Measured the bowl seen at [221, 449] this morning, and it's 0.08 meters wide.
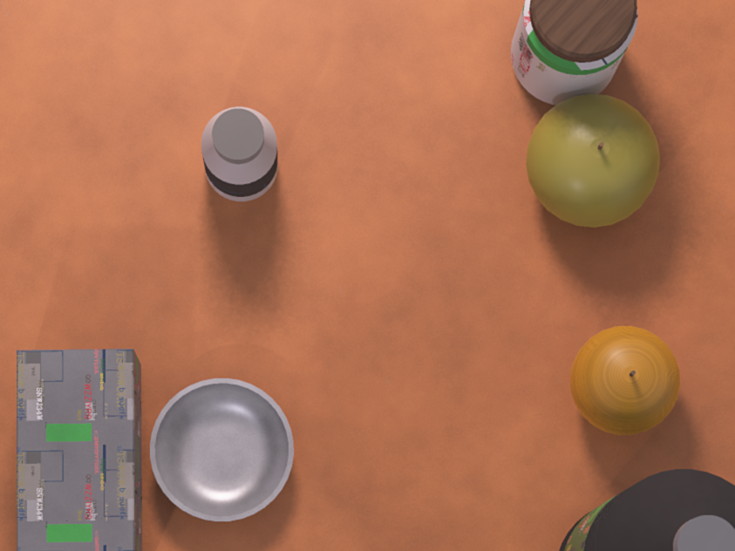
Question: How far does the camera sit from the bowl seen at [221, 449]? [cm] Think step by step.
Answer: Physical size = 8.0 cm (from the question)
Opposite edges: (150, 449), (293, 449)
Size in the image = 293 - 150 = 143 px
Focal length: about 2640 px
Depth = focal length * physical size / size in the image = 2640 * 8.0 / 143 = 147.7 cm
